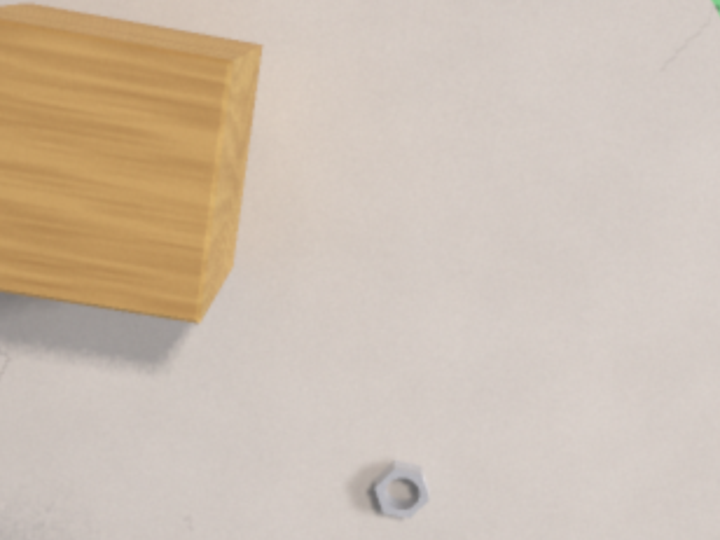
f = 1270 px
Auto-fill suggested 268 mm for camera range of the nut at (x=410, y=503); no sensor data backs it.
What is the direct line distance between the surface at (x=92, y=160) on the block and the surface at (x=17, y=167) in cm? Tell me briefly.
About 1.1 cm apart.

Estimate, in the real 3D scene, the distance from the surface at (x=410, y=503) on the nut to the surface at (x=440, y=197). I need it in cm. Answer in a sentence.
The distance is about 6.2 cm.

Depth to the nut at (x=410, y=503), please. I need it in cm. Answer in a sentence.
The camera is 25.2 cm from the nut at (x=410, y=503).

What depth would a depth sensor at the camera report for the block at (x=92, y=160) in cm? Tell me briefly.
Depth: 19.9 cm.

